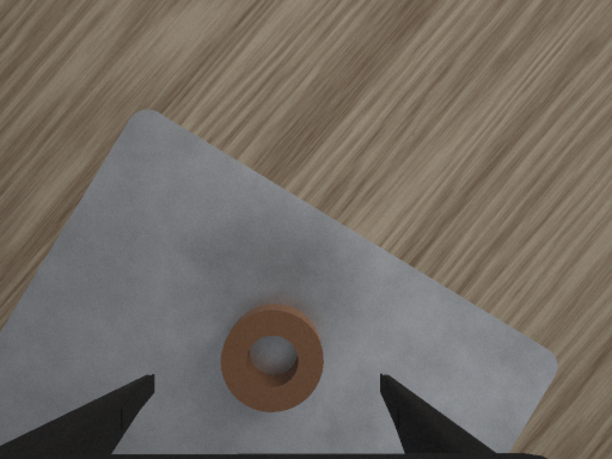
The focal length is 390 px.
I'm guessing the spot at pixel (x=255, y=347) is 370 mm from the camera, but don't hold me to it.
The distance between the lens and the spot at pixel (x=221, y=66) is 257 mm.
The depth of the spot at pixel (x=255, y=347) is 260 mm.
